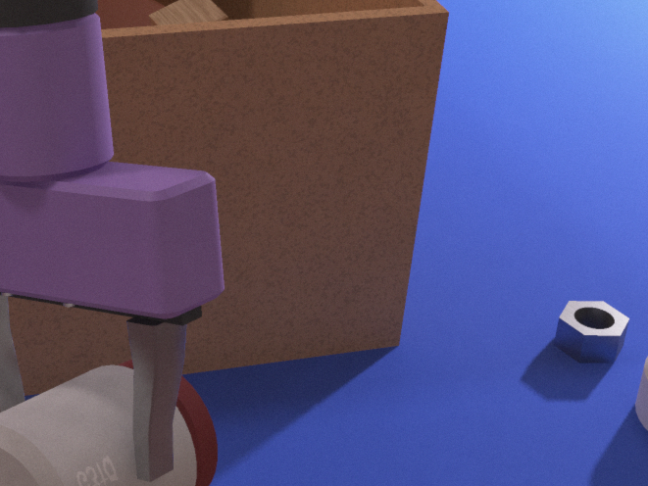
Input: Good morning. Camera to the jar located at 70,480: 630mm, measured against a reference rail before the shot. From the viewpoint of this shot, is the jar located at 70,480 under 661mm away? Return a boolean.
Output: true
